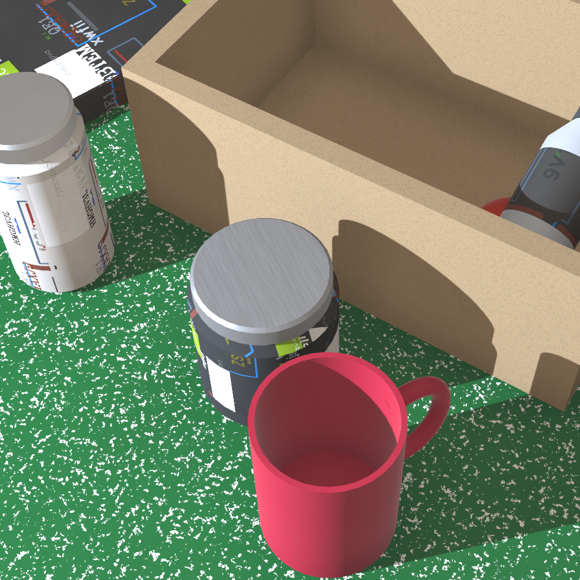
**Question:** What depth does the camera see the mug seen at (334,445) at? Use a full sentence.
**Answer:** The camera is separated from the mug seen at (334,445) by 0.612 m.

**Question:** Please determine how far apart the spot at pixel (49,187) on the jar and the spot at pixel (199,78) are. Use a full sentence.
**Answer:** Going straight from the spot at pixel (49,187) on the jar to the spot at pixel (199,78) covers 0.135 m.

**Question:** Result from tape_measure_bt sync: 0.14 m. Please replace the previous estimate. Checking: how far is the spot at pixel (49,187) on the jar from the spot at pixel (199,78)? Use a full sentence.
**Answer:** A straight line from the spot at pixel (49,187) on the jar to the spot at pixel (199,78) would be 0.14 m long.

